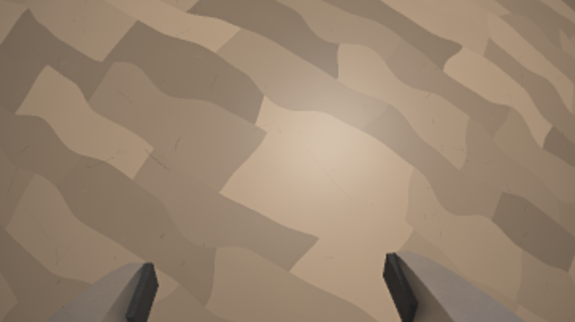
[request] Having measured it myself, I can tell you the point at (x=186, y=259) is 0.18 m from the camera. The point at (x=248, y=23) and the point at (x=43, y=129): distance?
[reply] The direct distance between the point at (x=248, y=23) and the point at (x=43, y=129) works out to 0.147 m.
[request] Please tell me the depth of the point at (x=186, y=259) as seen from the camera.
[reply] The point at (x=186, y=259) sits 0.18 m from the camera.
